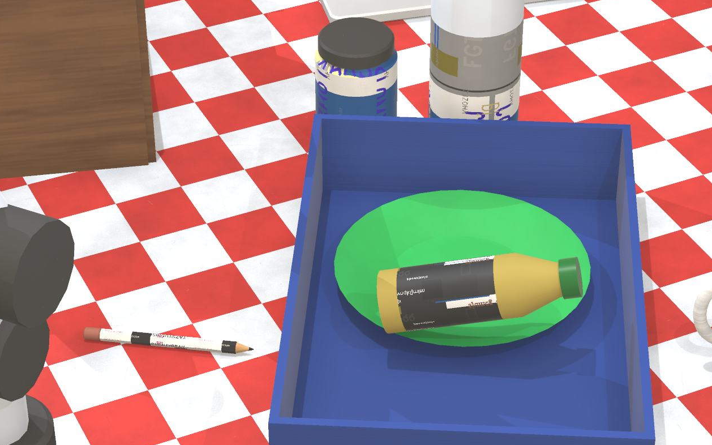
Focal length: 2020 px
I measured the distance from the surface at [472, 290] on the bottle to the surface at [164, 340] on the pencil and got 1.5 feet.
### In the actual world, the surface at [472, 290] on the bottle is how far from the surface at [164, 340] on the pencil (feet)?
1.5

